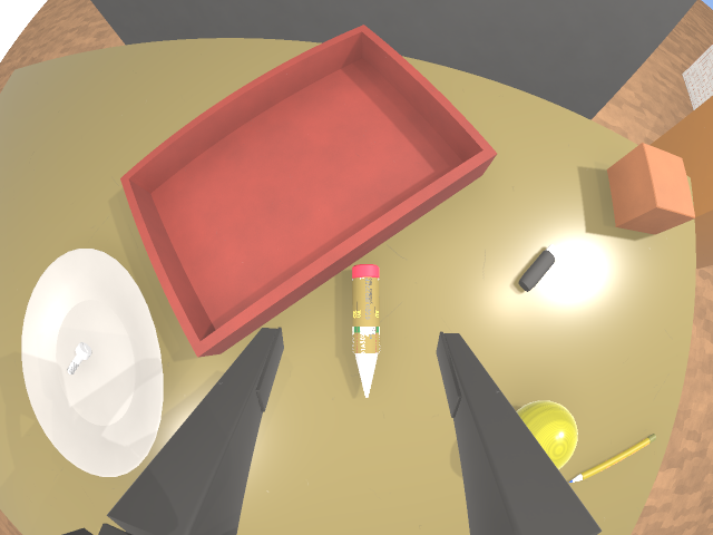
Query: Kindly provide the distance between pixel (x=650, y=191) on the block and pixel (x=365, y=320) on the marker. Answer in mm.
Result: 244 mm
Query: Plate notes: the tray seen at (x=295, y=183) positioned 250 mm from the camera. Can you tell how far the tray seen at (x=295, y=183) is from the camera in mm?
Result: 250 mm
